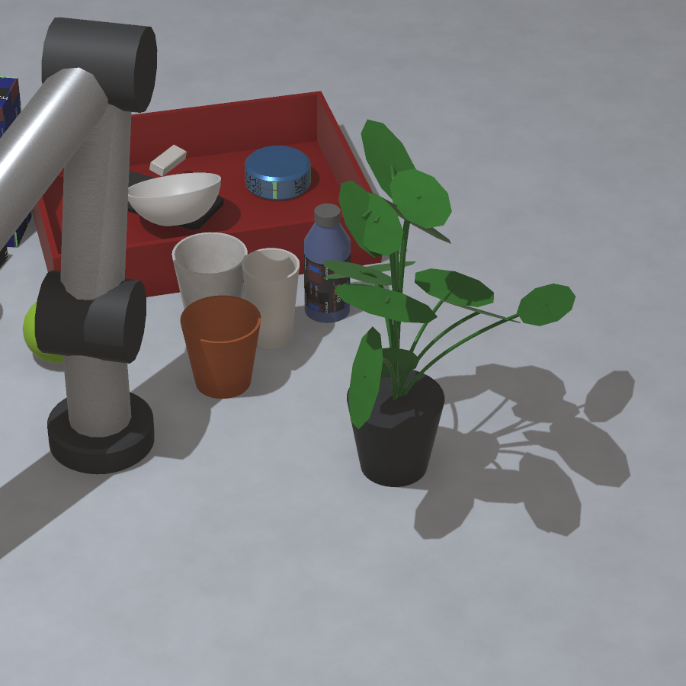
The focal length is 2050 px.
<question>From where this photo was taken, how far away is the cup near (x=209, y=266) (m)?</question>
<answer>2.43</answer>
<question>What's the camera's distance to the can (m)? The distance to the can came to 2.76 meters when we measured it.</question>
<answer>2.76</answer>
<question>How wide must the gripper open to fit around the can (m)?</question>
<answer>0.09</answer>
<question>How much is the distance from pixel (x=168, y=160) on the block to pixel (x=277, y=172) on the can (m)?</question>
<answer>0.15</answer>
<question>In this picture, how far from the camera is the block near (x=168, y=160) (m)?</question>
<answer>2.74</answer>
